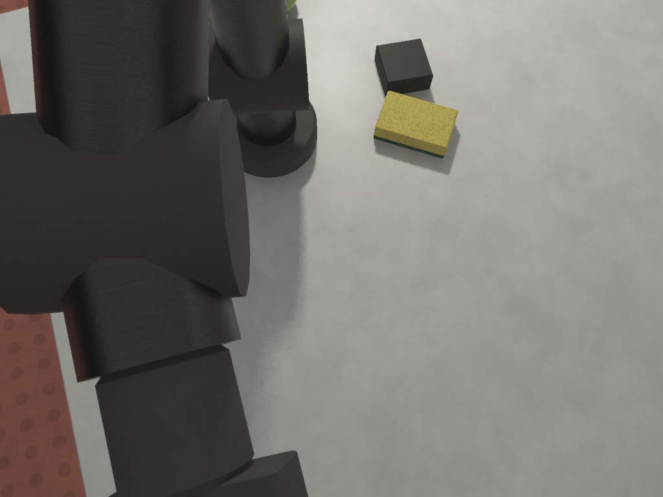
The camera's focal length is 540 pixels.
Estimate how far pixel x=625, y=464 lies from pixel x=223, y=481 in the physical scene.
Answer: About 0.496 meters.
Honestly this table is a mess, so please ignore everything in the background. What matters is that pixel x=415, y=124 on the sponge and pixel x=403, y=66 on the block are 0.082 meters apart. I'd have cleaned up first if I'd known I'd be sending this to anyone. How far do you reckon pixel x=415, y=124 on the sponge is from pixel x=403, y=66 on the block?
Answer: 0.082 meters.
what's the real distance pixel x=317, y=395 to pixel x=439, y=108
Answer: About 0.372 meters.
